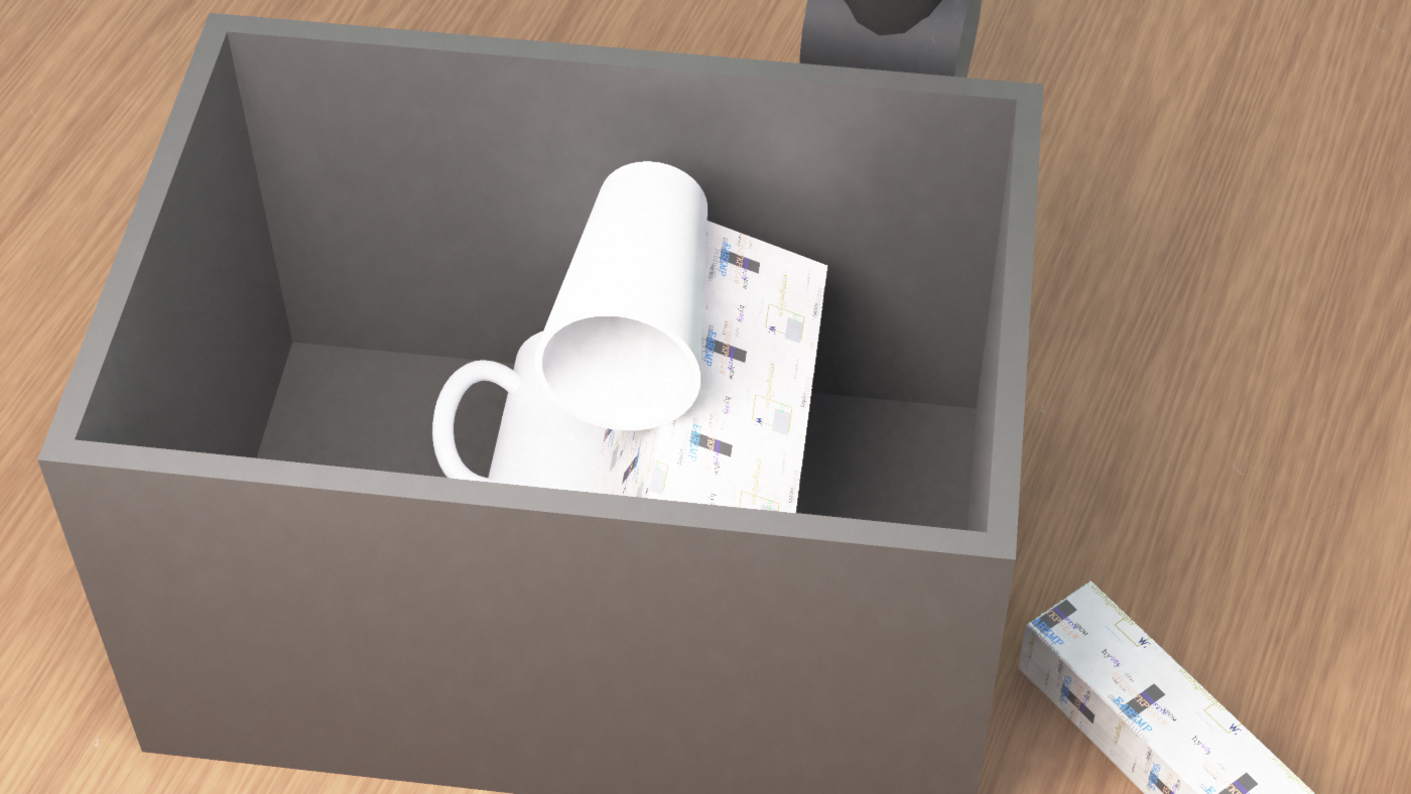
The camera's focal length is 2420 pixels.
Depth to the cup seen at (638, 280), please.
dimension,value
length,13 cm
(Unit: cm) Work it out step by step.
Real size = 13.0 cm (from the question)
Endpoints: (615, 428), (626, 165)
Size in the image = sqrt((626 - 615)^2 + (428 - 165)^2) = 263 px
Depth = focal length * real size / size in the image = 2420 * 13.0 / 263 = 119.6 cm
